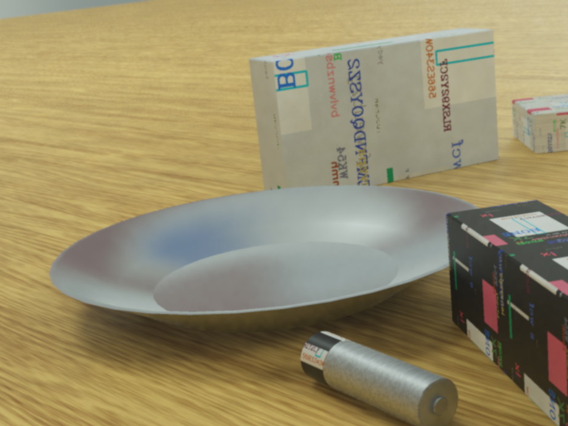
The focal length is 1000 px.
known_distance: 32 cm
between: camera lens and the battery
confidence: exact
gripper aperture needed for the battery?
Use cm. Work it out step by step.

Distance = 32.0 cm (your figure)
Edge pixels: (369, 404), (389, 356)
Apparent size = √((389 - 369)² + (404 - 356)²) = 52 px
True size = distance · apparent size / focal length = 32.0 · 52 / 1000 = 1.7 cm
